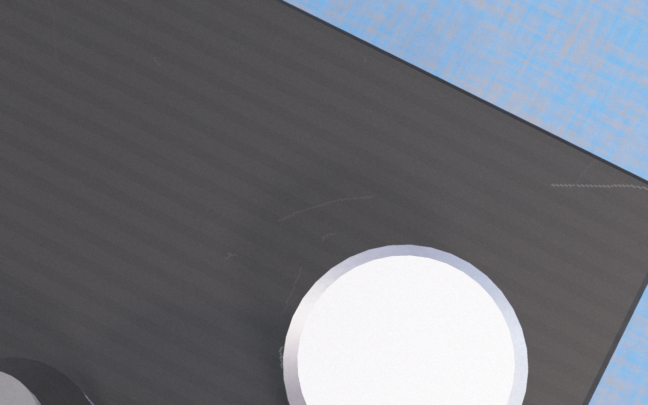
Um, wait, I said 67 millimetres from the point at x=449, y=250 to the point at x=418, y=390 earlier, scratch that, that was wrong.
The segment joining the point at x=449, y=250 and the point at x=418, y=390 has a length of 140 millimetres.
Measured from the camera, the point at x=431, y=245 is 613 millimetres away.
